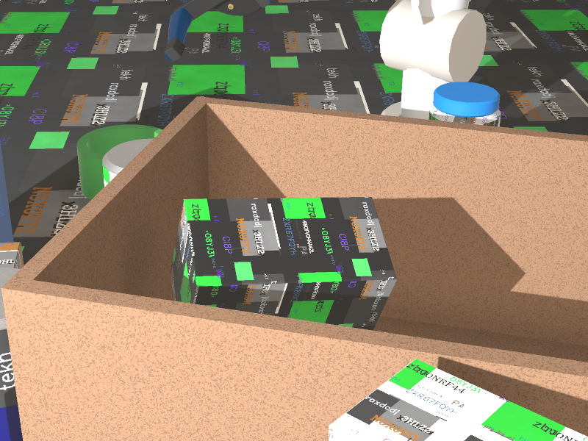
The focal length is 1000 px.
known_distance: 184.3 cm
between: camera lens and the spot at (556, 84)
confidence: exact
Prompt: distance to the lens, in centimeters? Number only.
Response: 184.3

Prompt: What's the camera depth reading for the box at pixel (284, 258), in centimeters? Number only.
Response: 84.2

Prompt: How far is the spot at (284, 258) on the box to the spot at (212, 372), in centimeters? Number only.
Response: 16.9

